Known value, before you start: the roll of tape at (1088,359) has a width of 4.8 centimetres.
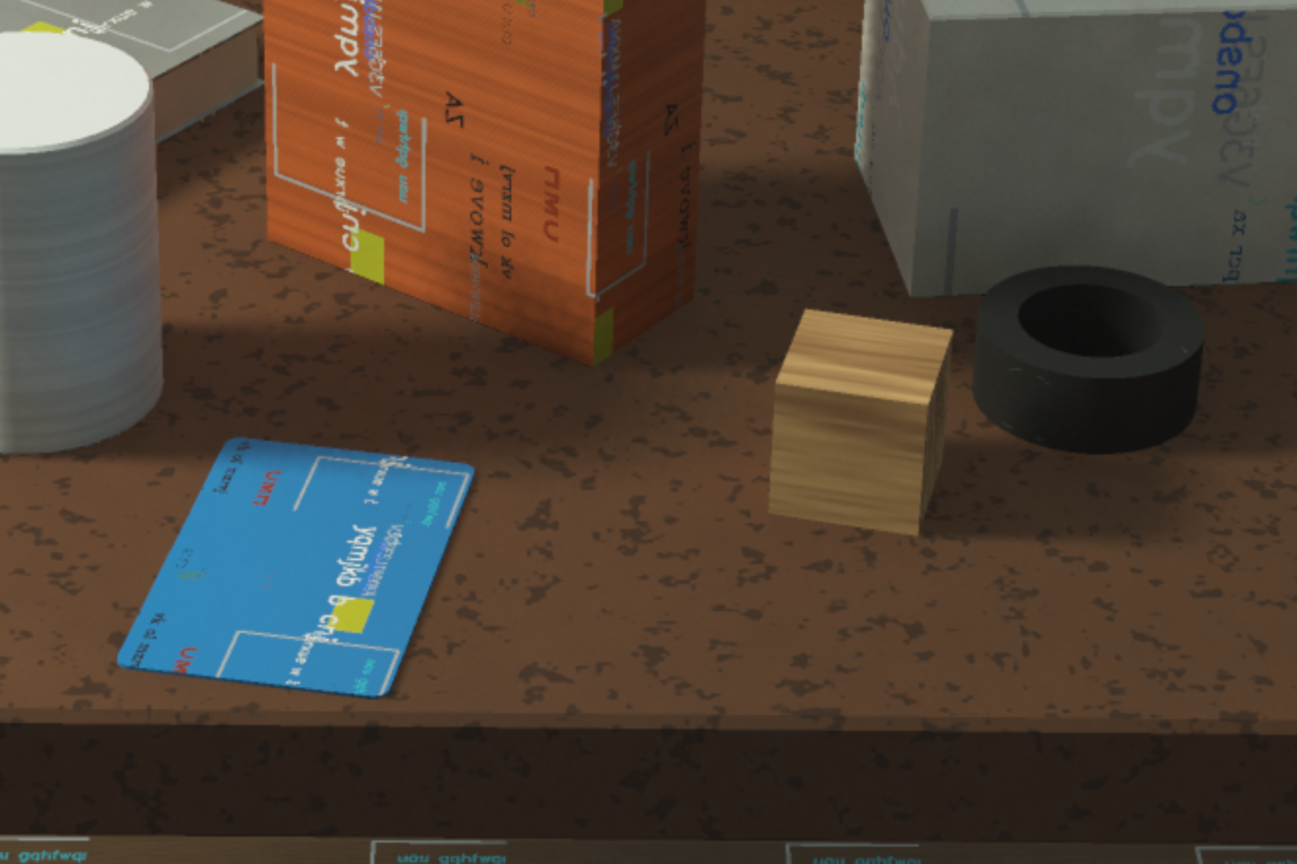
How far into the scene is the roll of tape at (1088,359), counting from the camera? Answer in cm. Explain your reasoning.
Physical size = 4.8 cm (from the question)
Endpoints: (976, 348), (1200, 371)
Apparent size = √((1200 - 976)² + (371 - 348)²) = 225 px
Focal length ≈ 3910 px
Depth = focal length × physical size / apparent size = 3910 × 4.8 / 225 = 83.4 cm
